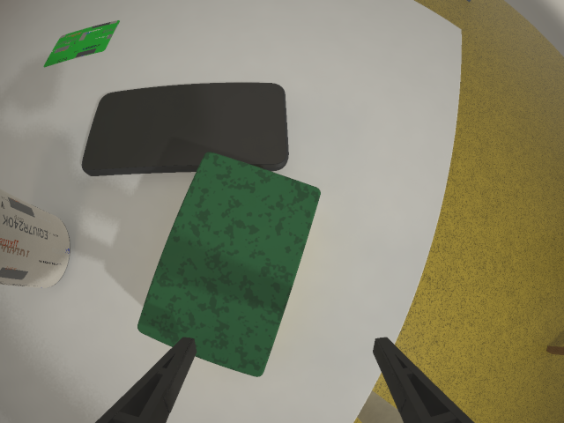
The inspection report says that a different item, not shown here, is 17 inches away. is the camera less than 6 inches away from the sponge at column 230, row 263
yep
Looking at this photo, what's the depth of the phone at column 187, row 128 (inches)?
roughly 6.7 inches
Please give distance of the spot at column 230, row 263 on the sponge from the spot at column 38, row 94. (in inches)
roughly 10.4 inches
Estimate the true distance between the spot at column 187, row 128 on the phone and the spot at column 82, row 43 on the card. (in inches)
roughly 7.7 inches
